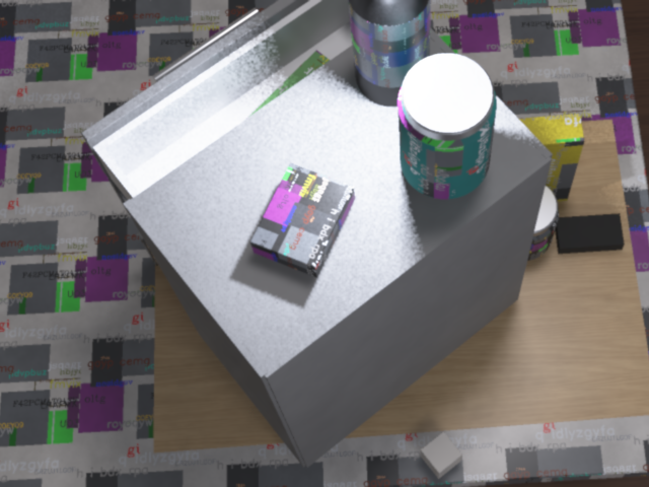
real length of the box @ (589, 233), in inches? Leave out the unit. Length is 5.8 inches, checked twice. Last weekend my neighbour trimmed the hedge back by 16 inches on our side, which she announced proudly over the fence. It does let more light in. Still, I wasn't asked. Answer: 5.8
